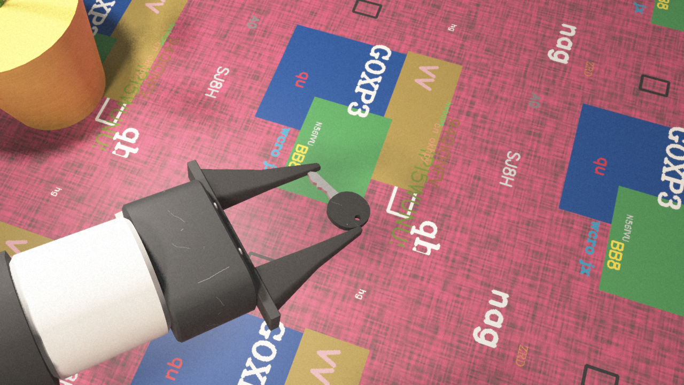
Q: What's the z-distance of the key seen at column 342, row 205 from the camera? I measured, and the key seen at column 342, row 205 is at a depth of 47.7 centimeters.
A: 47.7 centimeters from the camera.
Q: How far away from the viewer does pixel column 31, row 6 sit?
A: Depth: 64.4 centimeters.
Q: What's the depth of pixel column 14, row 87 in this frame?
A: The depth is 64.6 centimeters.
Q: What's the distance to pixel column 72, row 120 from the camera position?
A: The depth is 75.2 centimeters.
